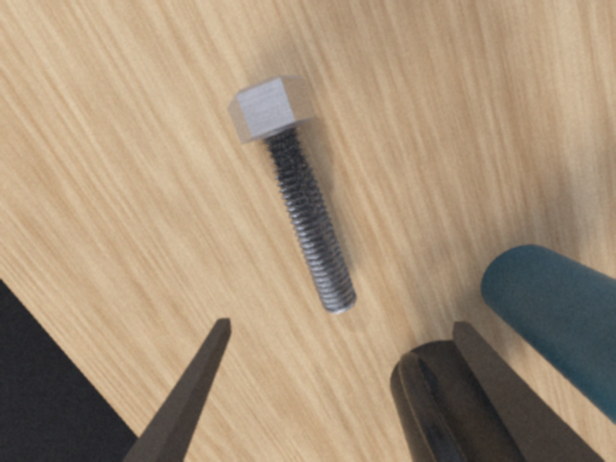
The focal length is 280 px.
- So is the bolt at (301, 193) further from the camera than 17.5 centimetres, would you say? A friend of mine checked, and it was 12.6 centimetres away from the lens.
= no
